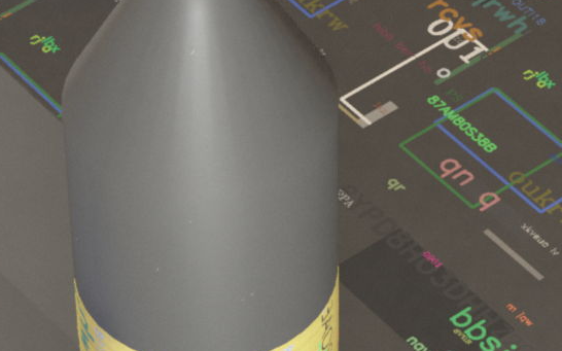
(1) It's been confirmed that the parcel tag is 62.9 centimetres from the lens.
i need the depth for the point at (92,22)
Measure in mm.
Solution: 2744mm.
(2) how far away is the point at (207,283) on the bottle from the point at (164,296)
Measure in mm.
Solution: 16mm.
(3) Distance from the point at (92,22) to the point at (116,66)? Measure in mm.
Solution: 1653mm.
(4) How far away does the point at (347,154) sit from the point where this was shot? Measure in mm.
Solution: 2642mm.
